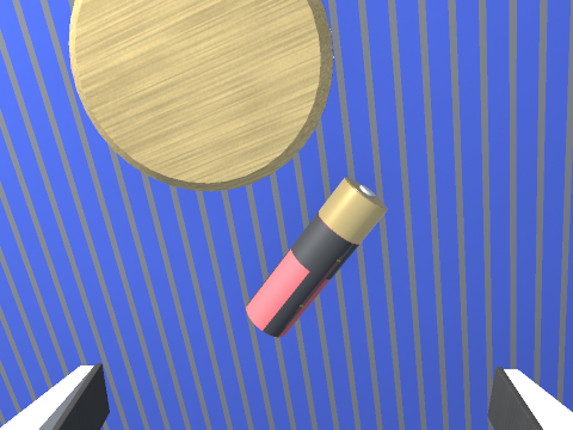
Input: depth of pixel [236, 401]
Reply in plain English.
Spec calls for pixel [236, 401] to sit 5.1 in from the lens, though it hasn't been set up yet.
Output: Along the camera's viewing axis, pixel [236, 401] is 8.9 in out.
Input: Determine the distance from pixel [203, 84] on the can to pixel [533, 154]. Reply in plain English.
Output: As the crow flies, pixel [203, 84] on the can to pixel [533, 154] is 5.1 in.
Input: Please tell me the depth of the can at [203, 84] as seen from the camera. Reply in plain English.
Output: The range from the camera to the can at [203, 84] is 5.7 in.
